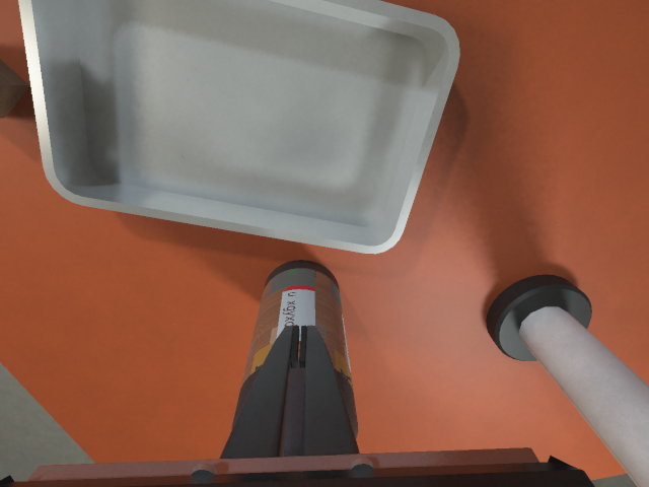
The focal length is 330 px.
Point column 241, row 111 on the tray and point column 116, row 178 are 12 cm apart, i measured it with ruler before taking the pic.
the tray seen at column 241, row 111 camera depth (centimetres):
25.8
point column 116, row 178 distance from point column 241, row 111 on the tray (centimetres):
12
